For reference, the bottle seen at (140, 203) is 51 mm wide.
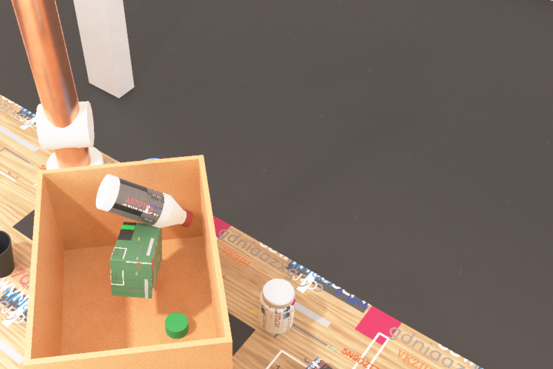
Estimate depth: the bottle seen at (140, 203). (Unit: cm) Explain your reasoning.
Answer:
Physical span = 5.1 cm, as given
Endpoints: (139, 221), (150, 188)
Span in the image = sqrt((150 - 139)**2 + (221 - 188)**2) = 35 px
Focal length ~ 700 px
Depth = focal length * physical span / span in the image = 700 * 5.1 / 35 = 102.0 cm
